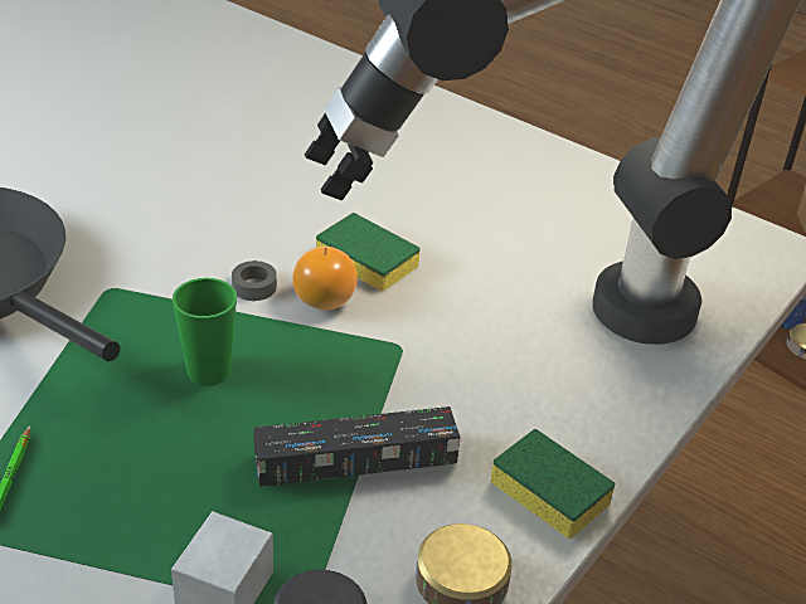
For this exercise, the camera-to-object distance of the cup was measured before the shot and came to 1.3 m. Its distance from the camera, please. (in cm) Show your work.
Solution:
Depth = 130.0 cm (your figure)
There's nothing to calculate: the depth is 130.0 cm.
